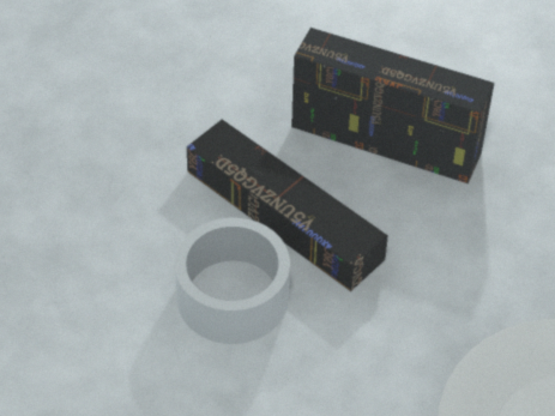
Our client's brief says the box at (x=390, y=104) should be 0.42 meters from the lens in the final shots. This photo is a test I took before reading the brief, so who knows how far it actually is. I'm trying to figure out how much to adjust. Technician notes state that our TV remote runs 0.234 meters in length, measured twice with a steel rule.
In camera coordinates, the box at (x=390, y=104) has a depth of 1.286 meters.
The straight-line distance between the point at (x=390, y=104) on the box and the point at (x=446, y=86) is 0.053 meters.
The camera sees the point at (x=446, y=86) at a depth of 1.266 meters.
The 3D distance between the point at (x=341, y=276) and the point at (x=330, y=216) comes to 0.052 meters.
